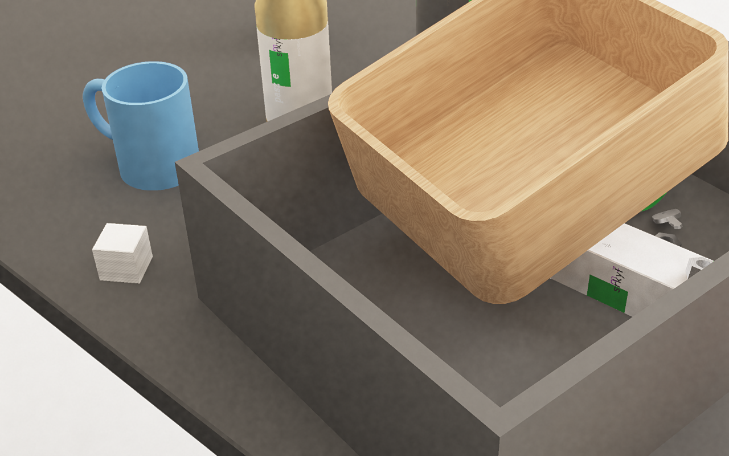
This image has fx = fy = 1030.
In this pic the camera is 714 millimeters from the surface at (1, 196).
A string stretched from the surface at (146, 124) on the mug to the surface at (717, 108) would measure 359 millimeters.
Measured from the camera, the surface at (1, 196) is 714 millimeters away.
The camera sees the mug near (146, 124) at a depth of 681 millimeters.
